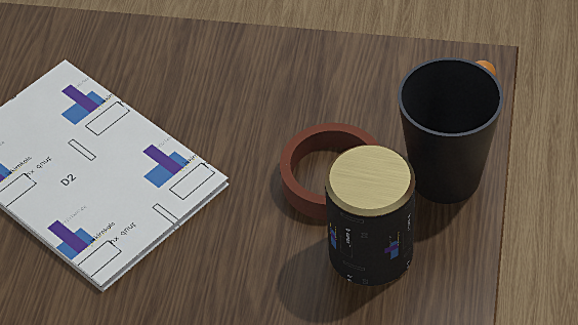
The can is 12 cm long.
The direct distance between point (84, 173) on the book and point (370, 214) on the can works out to 29.5 cm.
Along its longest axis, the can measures 12 cm.
